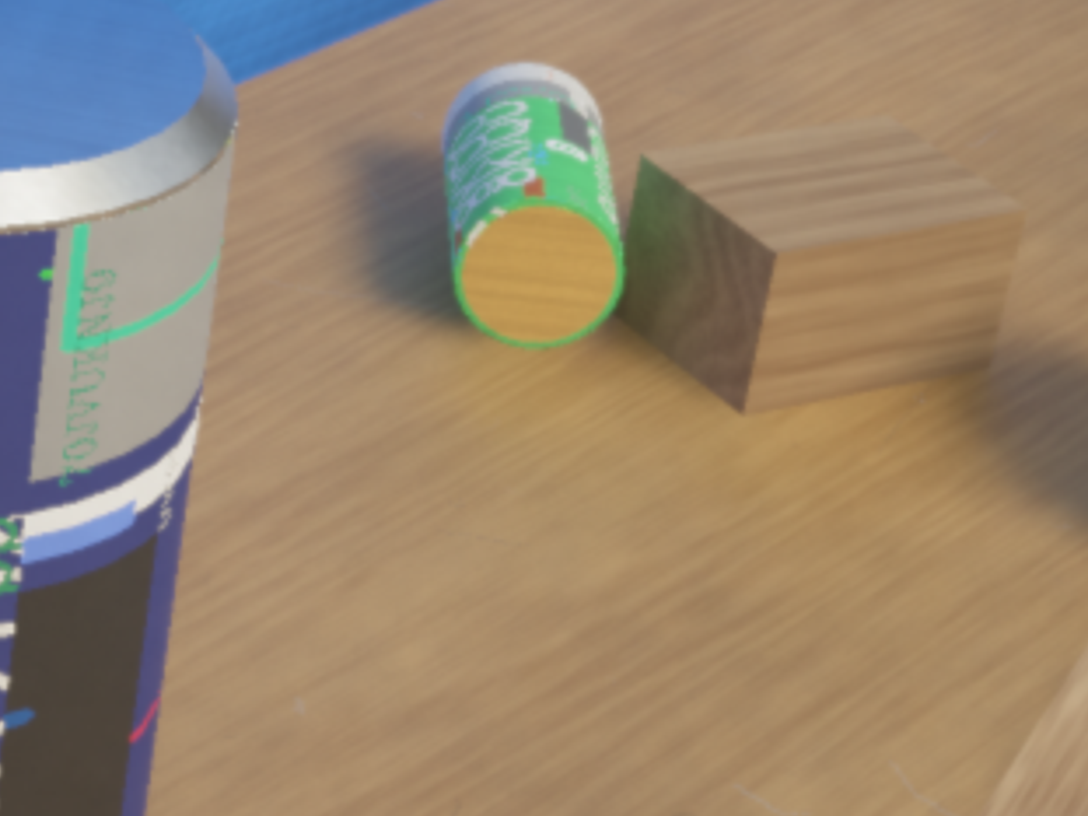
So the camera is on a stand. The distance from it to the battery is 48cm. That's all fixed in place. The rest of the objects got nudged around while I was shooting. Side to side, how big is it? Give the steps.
Distance = 48.0 cm, as given
Edges: (448, 212), (612, 199)
Size in pixels = sqrt((612 - 448)**2 + (212 - 199)**2) = 165 px
Focal length ~ 4210 px
True size = distance * size in pixels / focal length = 48.0 * 165 / 4210 = 1.9 cm
